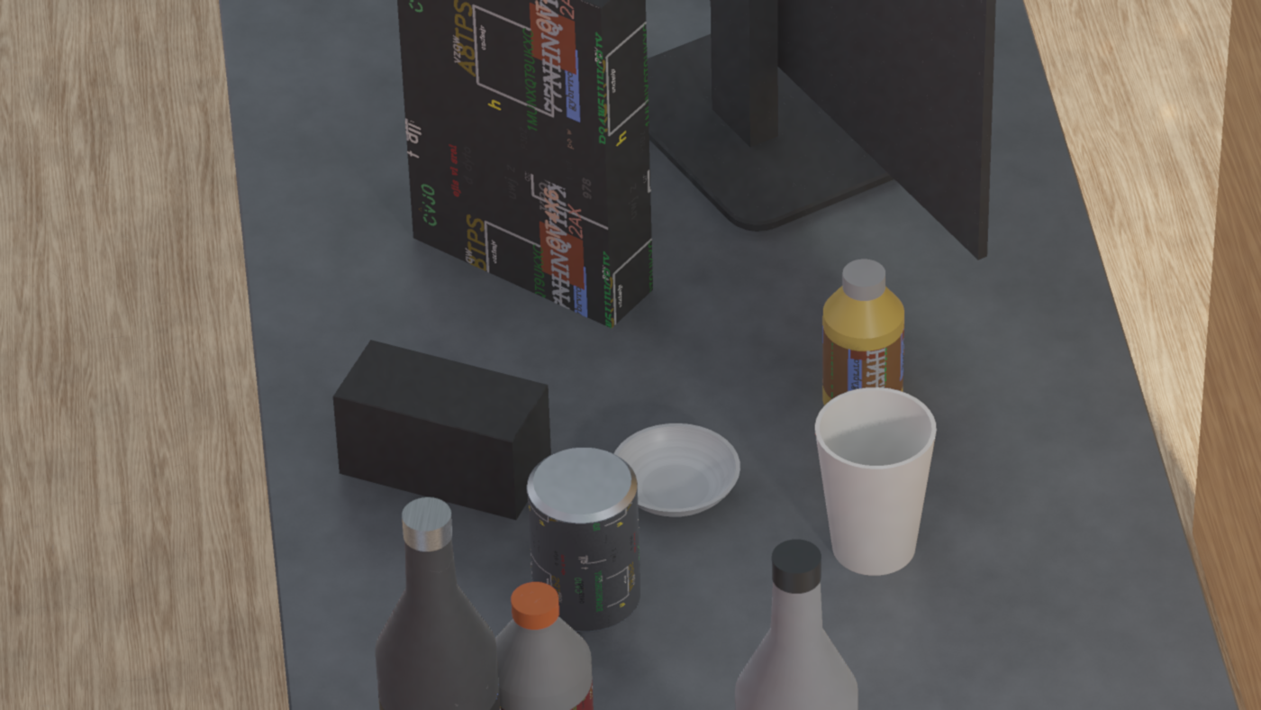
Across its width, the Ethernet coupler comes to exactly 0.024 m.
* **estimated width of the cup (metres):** 0.07
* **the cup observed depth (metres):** 3.28
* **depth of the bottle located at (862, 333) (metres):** 3.41
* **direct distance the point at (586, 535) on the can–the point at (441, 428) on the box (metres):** 0.17
